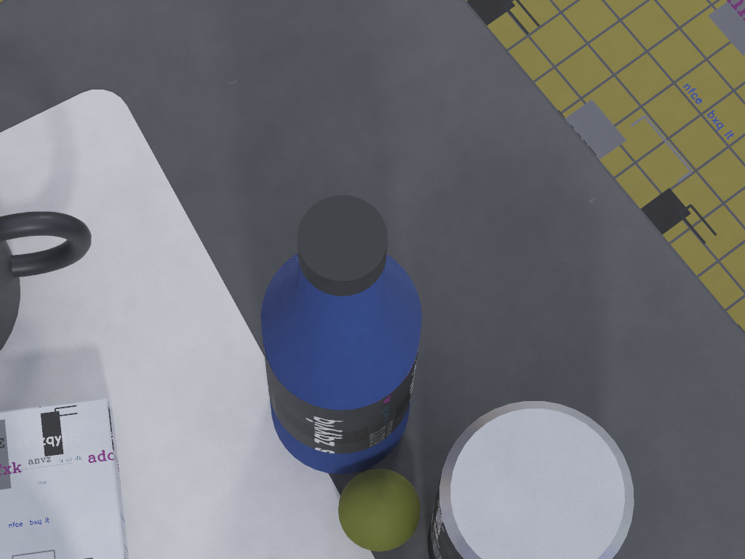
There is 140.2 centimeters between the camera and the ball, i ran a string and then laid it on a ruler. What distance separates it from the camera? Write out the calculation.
Depth = 140.2 cm, as given
There's nothing to calculate: the depth is 140.2 cm.
